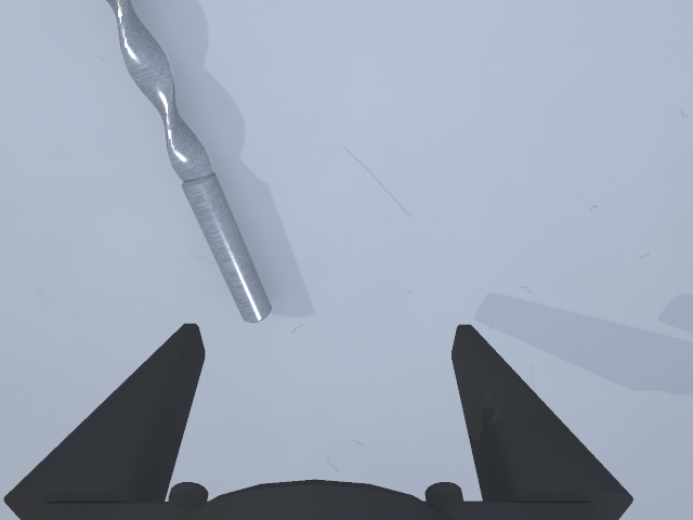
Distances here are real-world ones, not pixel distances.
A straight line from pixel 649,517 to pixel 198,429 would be 21.1 cm long.
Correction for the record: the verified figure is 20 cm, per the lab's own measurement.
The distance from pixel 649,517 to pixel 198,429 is 20 cm.
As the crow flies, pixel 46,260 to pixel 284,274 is 7.6 cm.
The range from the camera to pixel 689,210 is 13.7 cm.
